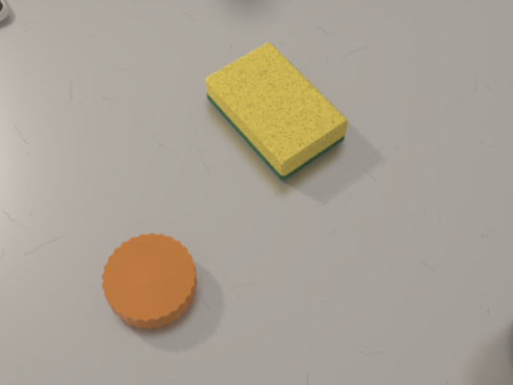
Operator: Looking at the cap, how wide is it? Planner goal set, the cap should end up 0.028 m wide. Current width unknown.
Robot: 0.057 m
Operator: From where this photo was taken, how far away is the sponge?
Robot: 0.466 m
